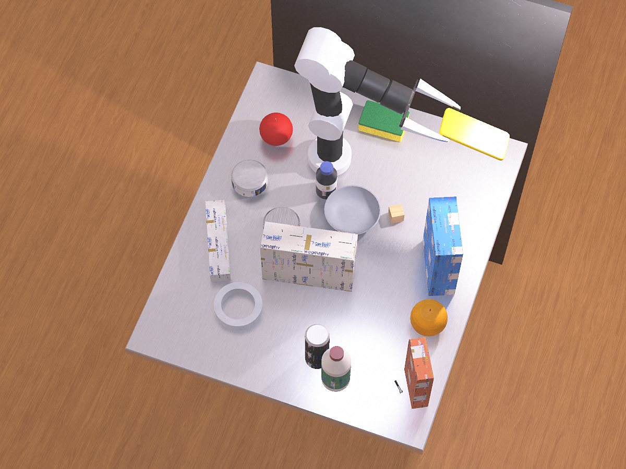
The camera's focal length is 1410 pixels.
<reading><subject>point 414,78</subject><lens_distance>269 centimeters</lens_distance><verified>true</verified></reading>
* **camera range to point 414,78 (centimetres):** 269
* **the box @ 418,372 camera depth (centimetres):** 222
